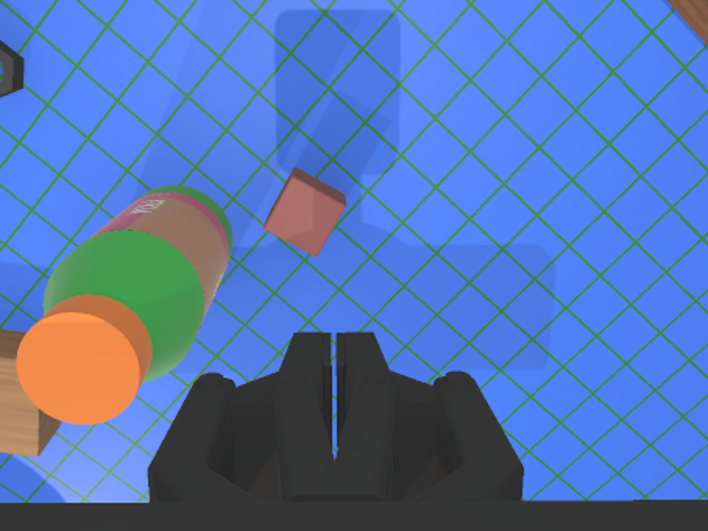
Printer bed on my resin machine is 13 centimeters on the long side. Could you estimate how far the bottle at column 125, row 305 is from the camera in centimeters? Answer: 18.3 centimeters
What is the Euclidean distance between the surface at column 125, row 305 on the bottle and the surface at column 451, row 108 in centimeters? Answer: 15.4 centimeters
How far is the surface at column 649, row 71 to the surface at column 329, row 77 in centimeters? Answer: 12.2 centimeters
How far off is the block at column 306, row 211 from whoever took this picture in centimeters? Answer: 26.5 centimeters
